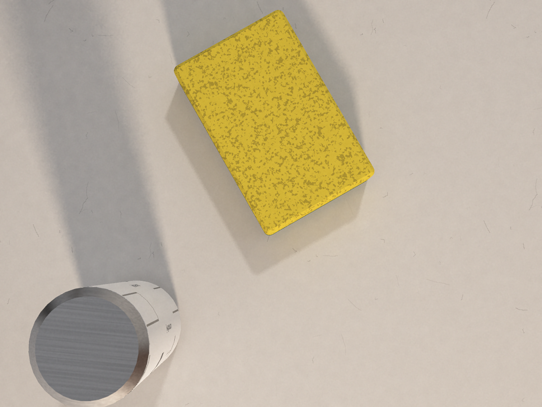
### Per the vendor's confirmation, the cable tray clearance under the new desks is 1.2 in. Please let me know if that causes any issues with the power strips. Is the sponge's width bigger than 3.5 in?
nope

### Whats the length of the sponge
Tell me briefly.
About 4.4 in, I think.

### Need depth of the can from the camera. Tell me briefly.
13.8 in, roughly.

